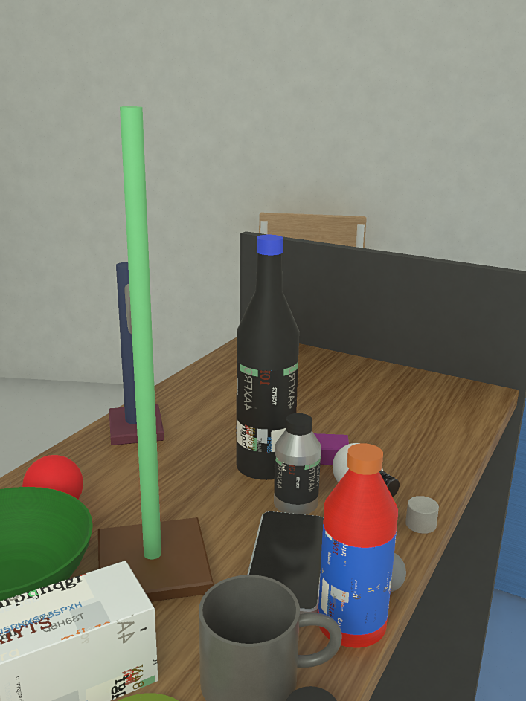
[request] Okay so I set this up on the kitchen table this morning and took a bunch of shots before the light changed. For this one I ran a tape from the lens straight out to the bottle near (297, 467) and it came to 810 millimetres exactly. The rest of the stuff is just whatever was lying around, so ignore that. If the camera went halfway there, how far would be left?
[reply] 405 millimetres
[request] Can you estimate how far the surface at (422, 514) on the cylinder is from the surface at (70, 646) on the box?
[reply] 409 millimetres
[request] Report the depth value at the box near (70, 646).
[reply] 552 millimetres
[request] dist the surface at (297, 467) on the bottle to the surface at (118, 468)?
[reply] 252 millimetres
